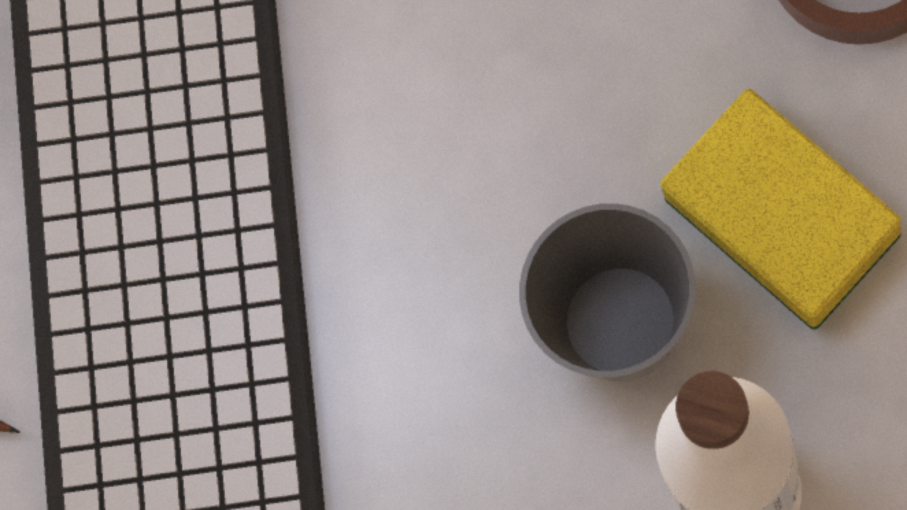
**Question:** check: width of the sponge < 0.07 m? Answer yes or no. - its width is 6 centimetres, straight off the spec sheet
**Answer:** yes

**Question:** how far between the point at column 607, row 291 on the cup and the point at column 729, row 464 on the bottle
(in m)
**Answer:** 0.19 m

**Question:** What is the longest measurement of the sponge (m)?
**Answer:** 0.09 m

